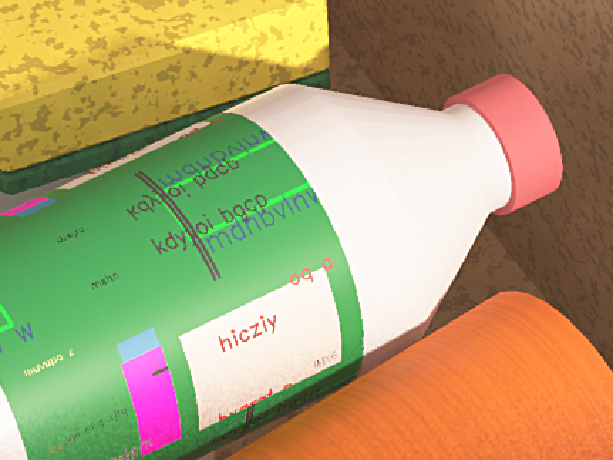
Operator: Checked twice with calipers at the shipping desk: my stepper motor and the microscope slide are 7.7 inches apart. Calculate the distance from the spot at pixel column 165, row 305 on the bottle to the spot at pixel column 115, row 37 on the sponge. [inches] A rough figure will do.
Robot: roughly 5 inches
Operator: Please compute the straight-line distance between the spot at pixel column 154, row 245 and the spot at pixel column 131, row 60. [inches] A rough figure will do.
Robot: roughly 4 inches
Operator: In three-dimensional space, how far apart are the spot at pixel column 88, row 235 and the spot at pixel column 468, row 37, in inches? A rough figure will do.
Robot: roughly 8 inches
